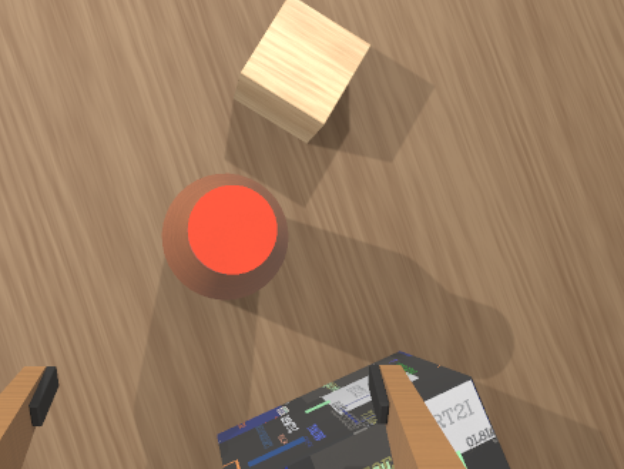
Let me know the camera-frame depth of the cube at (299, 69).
The camera is 30.9 cm from the cube at (299, 69).
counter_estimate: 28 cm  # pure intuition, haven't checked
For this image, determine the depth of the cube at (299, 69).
The depth is 30.9 cm.
